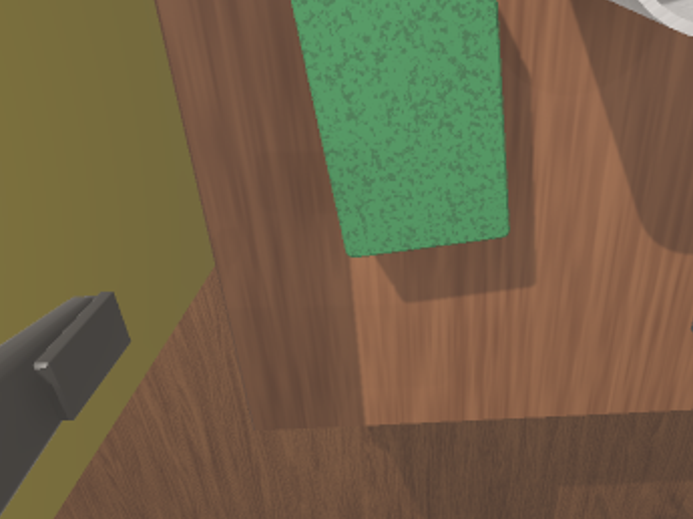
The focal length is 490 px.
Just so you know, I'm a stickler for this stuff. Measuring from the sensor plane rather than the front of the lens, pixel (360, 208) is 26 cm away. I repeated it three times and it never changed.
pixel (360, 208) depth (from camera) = 26 cm
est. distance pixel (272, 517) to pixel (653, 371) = 187 cm
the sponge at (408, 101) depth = 23 cm
